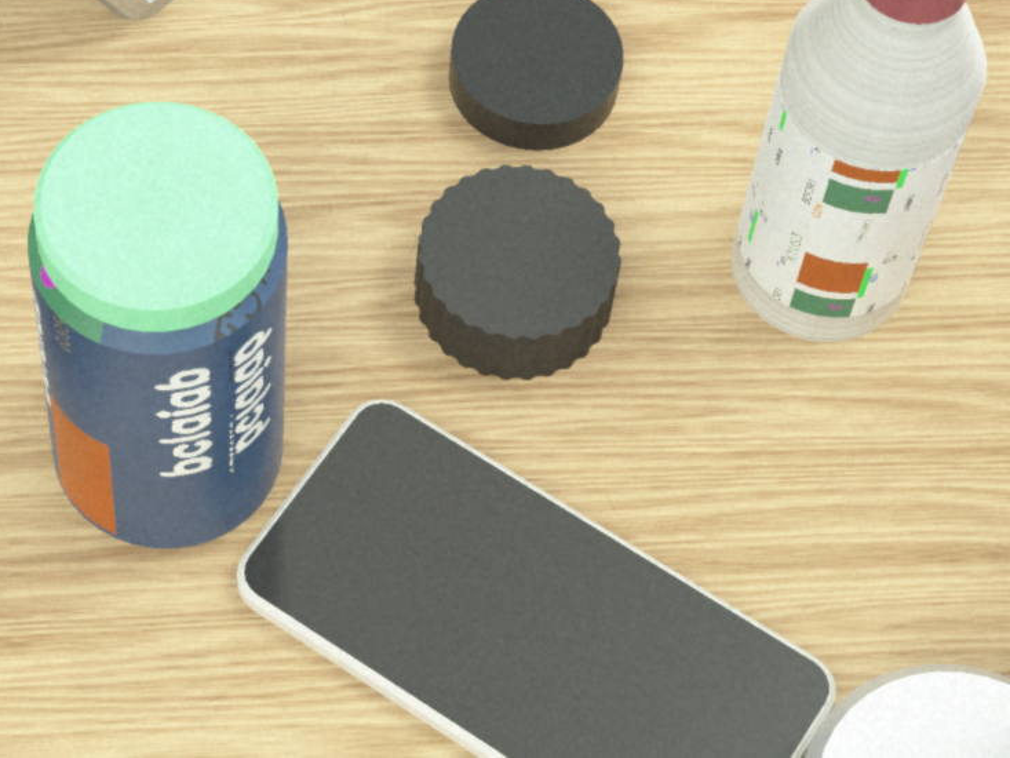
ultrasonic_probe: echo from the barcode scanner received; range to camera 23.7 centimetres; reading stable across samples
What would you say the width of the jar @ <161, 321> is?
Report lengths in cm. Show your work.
Distance ≈ 76.4 cm
Edge pixels: (37, 325), (285, 325)
Span in the image = 285 - 37 = 248 px
Focal length ≈ 2910 px
Physical span = distance · span in the image / focal length = 76.4 · 248 / 2910 = 6.5 cm
